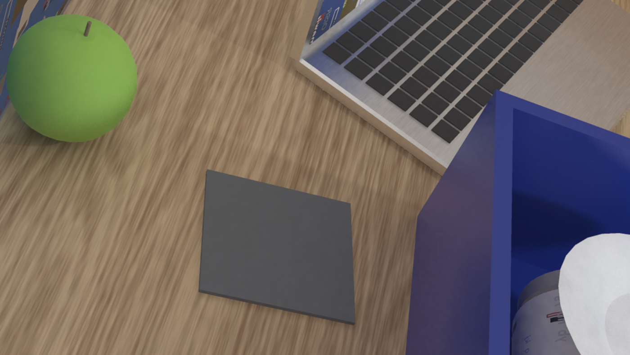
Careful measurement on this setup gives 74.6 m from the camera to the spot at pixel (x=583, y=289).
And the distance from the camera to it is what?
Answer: I think there's been a mix-up: it looks like 74.6cm, not 74.6 m.
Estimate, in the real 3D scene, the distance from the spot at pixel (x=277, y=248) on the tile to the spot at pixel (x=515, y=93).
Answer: 26.5cm
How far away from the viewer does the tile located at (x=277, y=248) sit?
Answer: 80.8cm
